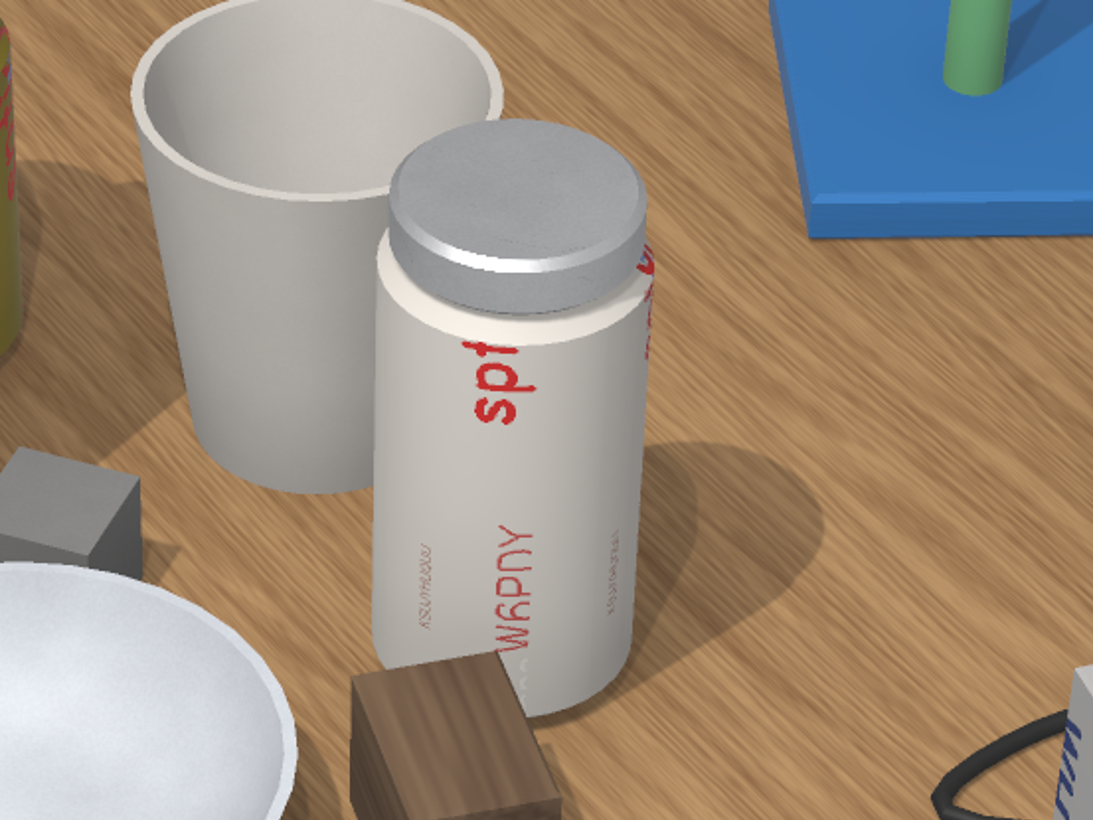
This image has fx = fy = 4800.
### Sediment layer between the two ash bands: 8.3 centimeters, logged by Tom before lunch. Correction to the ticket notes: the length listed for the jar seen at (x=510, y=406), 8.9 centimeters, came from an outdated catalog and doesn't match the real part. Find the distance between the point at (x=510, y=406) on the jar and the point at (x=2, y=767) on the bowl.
That's roughly 15 centimeters.

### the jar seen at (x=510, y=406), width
roughly 6 centimeters

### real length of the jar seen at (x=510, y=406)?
That's around 12.3 centimeters.

